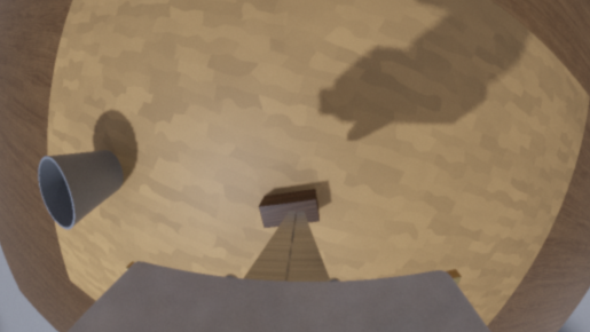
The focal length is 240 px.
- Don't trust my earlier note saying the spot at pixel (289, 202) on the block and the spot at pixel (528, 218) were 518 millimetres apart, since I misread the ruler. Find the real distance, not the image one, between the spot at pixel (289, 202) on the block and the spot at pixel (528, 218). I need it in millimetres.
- 386 millimetres.
